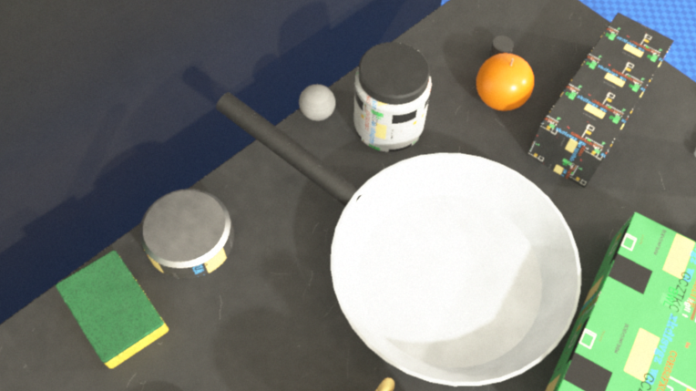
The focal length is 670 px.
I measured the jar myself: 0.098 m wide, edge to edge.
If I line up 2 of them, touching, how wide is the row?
0.196 m.
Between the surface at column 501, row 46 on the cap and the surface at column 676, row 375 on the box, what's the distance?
0.546 m.
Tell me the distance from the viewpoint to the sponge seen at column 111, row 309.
0.798 m.
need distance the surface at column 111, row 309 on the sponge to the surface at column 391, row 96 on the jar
0.427 m.
